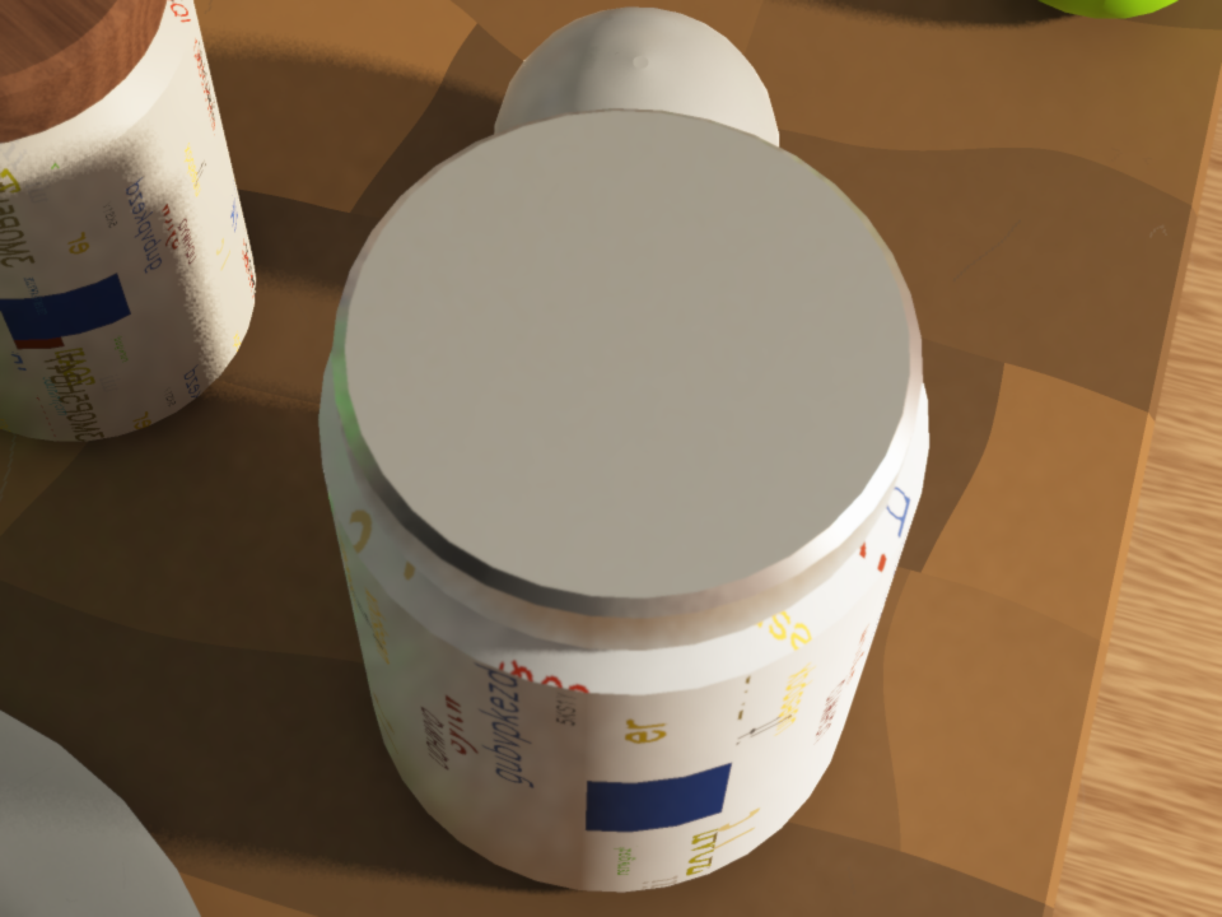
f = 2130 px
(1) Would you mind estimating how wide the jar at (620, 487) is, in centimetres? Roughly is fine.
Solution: 8 centimeters
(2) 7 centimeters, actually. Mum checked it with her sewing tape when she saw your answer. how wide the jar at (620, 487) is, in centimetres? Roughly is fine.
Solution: 7 centimeters
